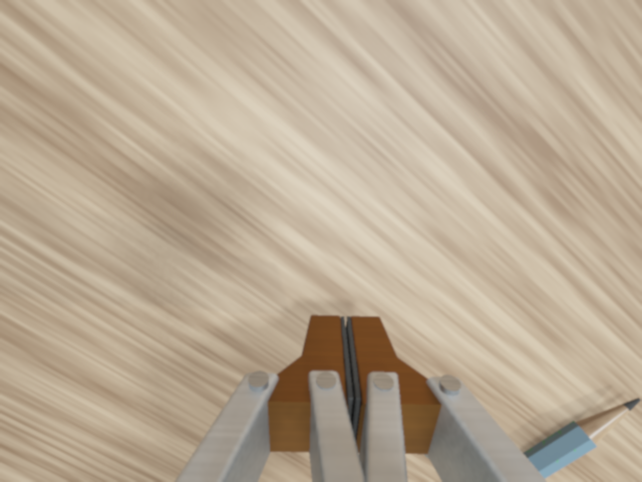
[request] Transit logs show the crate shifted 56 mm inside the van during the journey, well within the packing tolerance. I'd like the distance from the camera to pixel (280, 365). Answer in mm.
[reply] 128 mm
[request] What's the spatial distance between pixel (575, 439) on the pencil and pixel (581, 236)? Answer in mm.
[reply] 83 mm
